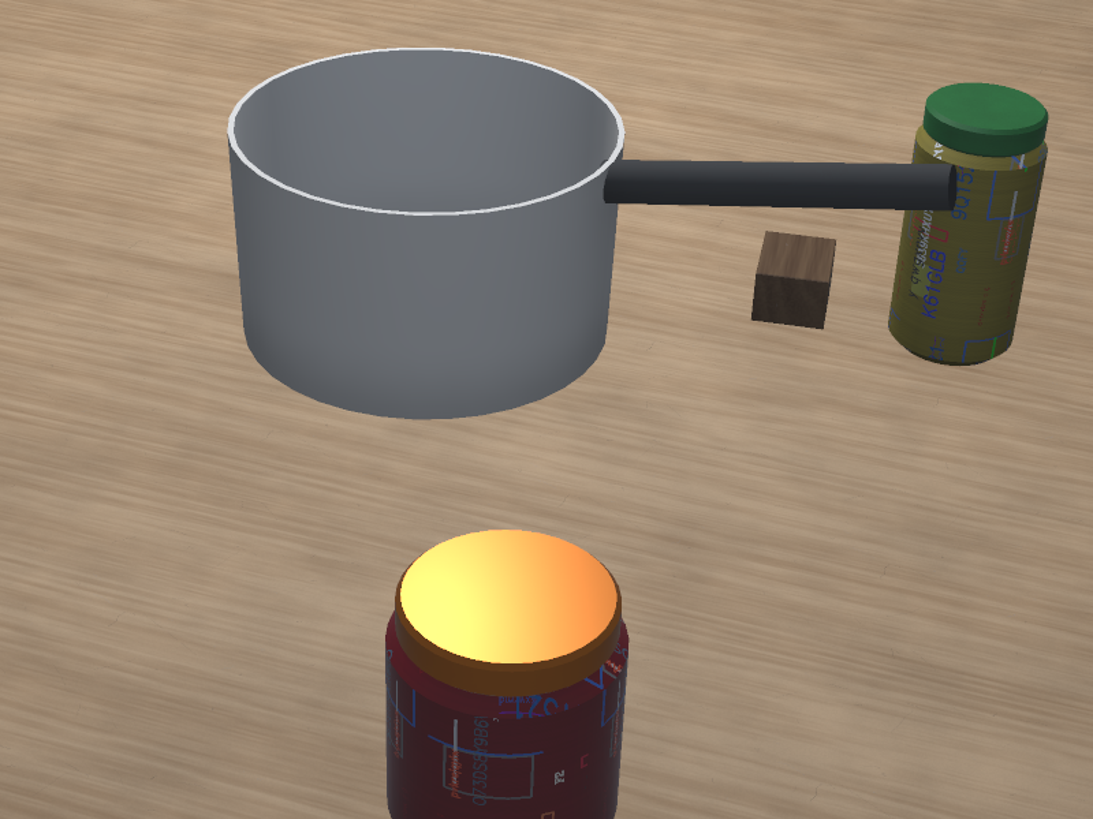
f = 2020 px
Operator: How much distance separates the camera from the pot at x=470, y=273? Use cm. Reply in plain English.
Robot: I'd estimate 95.8 cm.
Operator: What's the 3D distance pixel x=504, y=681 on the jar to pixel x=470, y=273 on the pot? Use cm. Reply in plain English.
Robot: Around 31.2 cm, point to point.
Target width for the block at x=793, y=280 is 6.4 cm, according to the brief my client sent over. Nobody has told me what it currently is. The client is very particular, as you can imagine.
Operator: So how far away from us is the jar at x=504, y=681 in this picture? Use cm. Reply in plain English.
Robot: Roughly 68.9 cm.
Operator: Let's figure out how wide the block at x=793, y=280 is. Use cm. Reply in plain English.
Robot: roughly 4 cm
